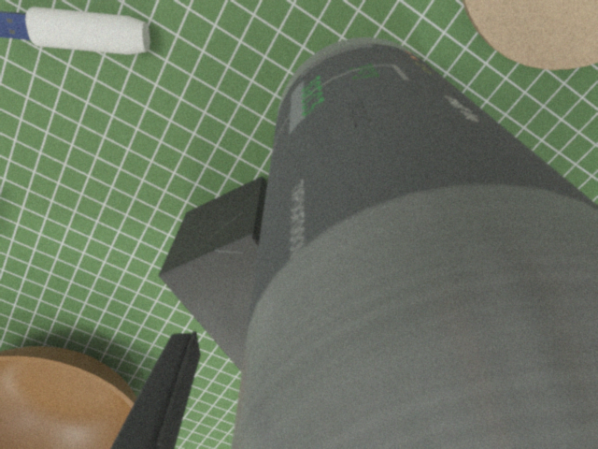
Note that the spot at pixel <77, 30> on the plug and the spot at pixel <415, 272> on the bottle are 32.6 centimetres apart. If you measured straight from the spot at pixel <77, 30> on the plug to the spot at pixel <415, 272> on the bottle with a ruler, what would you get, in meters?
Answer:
0.326 meters
